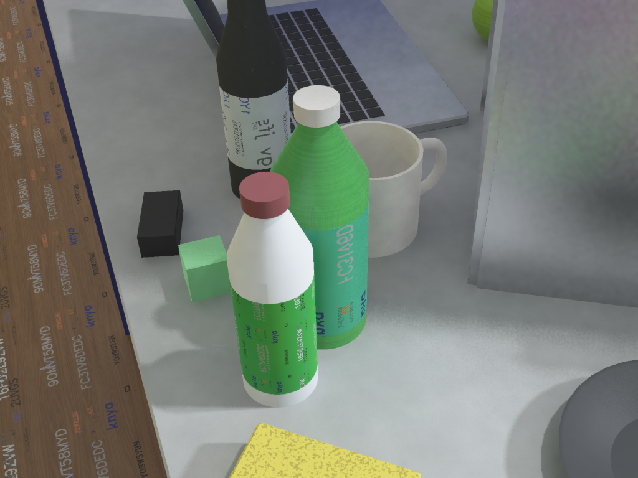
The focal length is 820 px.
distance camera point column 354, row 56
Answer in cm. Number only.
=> 94.8
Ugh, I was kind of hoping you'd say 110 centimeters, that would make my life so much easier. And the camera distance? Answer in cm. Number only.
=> 94.8
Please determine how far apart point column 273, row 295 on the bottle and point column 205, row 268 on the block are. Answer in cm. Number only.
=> 15.2
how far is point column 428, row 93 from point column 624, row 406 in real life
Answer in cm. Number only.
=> 42.6
